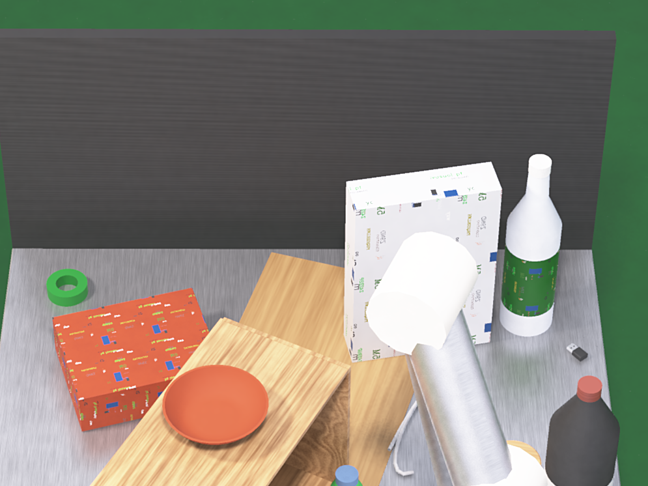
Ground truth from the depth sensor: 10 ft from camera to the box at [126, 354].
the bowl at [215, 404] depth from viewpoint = 9.1 ft.
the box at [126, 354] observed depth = 10 ft.
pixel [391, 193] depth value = 9.7 ft.
